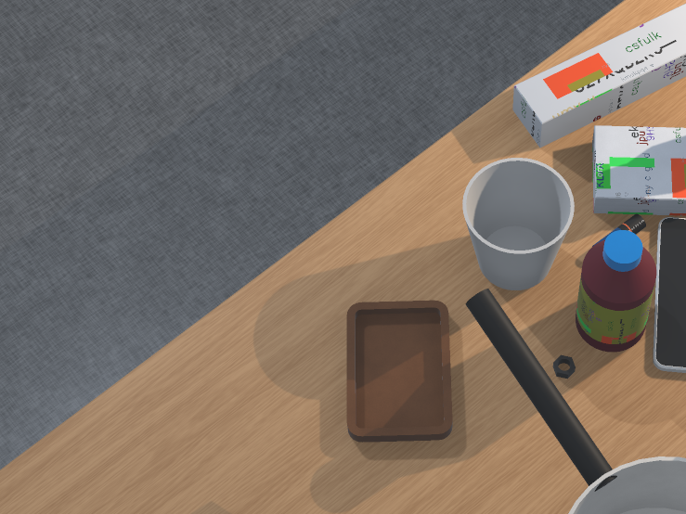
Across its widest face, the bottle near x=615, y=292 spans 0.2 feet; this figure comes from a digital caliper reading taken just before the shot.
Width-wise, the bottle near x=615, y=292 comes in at 0.2 feet.
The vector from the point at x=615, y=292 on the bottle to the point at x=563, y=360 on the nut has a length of 0.3 feet.
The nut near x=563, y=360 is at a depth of 4.9 feet.
